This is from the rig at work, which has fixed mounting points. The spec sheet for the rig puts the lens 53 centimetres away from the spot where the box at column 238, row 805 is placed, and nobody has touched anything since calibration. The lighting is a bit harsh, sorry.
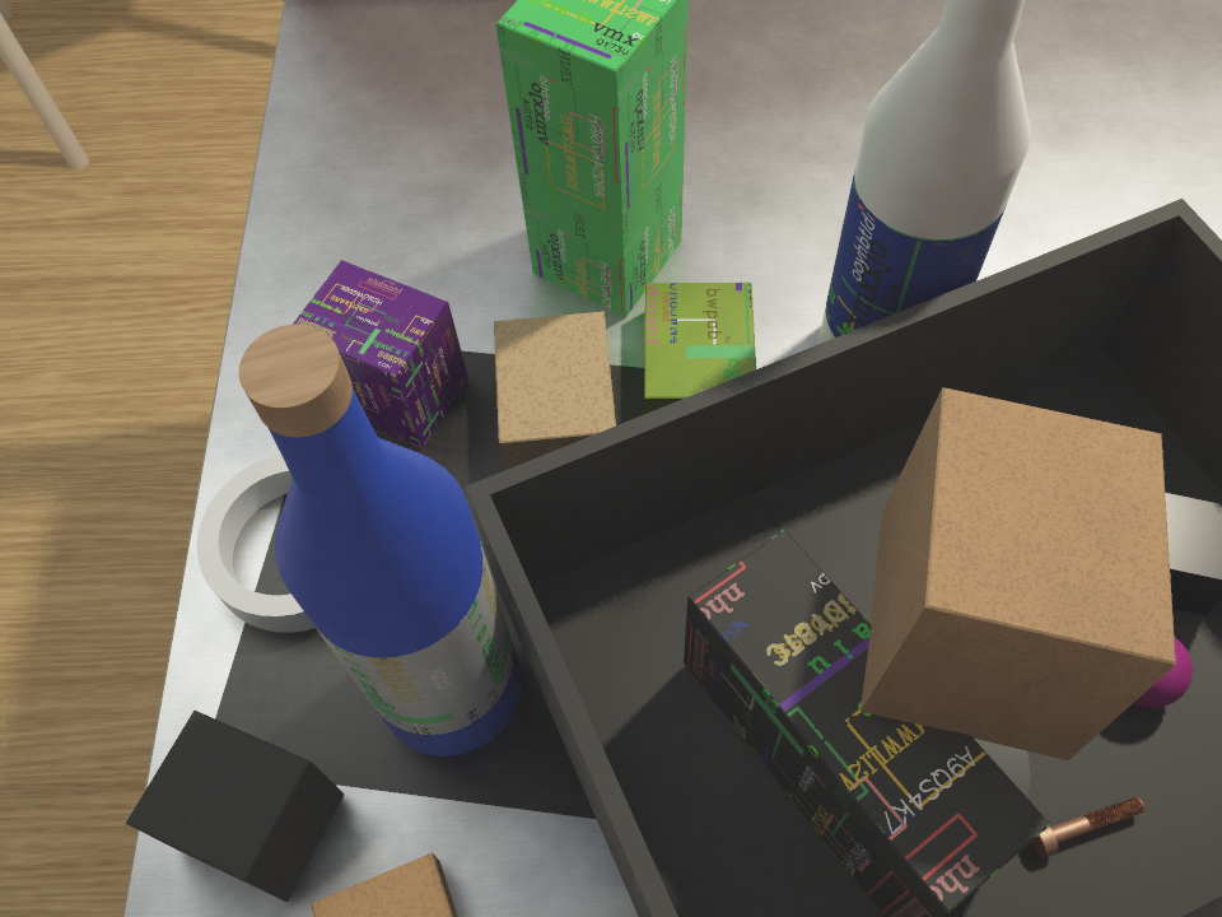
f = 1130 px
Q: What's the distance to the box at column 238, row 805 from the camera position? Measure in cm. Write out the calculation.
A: Depth = 53.0 cm (as stated)
There's nothing to calculate: the depth is 53.0 cm.
